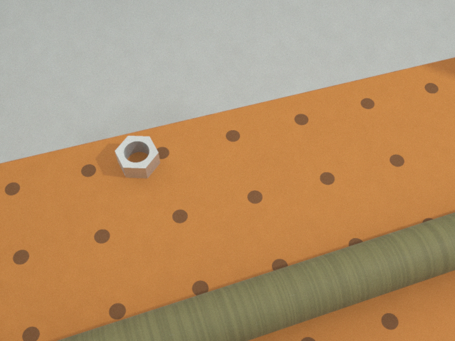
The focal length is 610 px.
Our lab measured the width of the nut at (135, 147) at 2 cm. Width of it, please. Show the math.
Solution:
Physical size = 2.0 cm, as given
There's nothing to calculate: the width is 2.0 cm.
